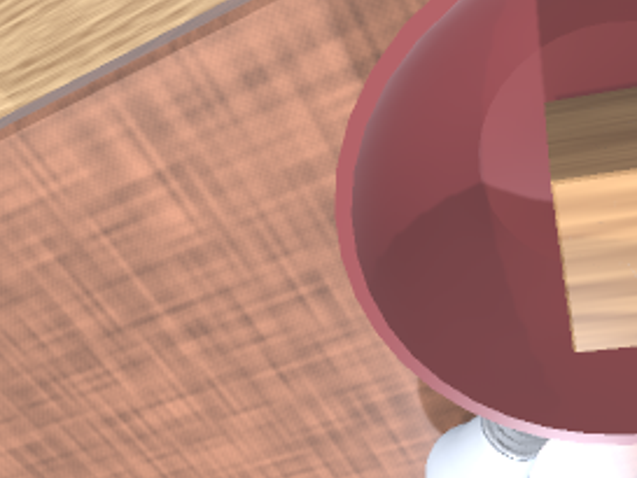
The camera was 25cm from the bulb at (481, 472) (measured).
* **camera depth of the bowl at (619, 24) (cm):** 19.3
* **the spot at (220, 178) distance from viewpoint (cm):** 25
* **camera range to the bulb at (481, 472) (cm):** 25
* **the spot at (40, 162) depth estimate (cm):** 26.2
